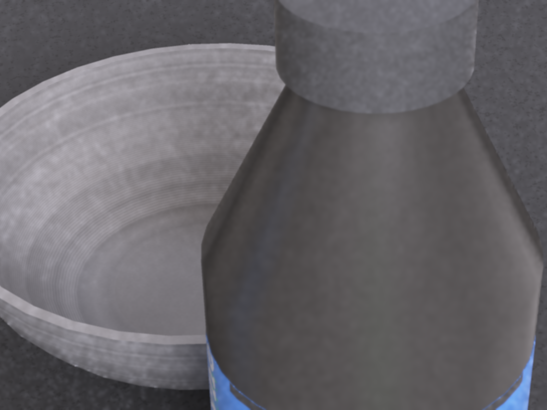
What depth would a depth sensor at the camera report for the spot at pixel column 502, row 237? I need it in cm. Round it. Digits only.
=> 21
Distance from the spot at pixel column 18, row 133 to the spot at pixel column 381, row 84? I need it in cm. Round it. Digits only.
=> 23
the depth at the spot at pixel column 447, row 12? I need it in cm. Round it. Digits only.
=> 19
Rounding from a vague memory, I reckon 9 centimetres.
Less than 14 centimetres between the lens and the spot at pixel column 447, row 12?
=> no
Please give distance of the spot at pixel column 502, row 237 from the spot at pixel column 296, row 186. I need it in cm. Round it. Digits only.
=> 3
